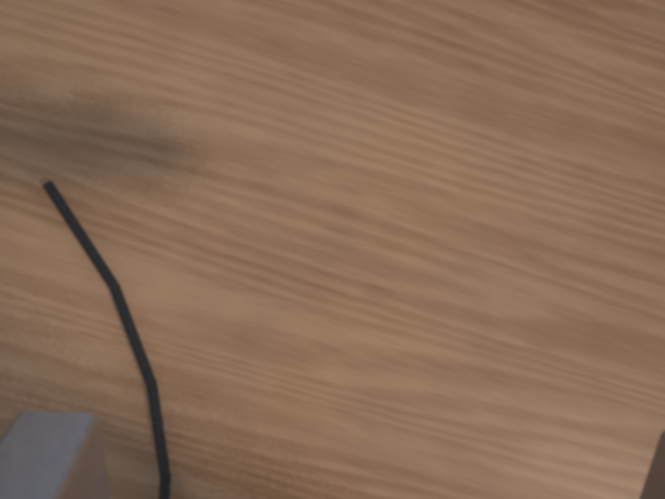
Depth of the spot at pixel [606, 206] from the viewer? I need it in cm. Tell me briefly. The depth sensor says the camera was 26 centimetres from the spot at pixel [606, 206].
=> You said it's 26 cm.
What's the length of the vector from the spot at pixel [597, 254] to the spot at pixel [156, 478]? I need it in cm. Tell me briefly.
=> I get 19.8 cm.
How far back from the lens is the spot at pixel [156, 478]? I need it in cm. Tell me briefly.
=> The depth is 23.5 cm.
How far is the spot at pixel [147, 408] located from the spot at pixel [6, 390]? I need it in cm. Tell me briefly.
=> 5.4 cm
